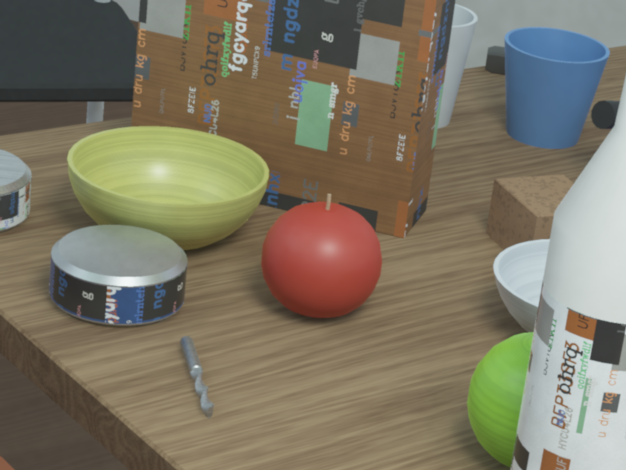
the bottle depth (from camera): 97 cm
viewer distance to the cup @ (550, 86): 156 cm
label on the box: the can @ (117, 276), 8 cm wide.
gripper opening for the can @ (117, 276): 8 cm
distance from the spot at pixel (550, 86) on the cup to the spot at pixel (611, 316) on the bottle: 59 cm
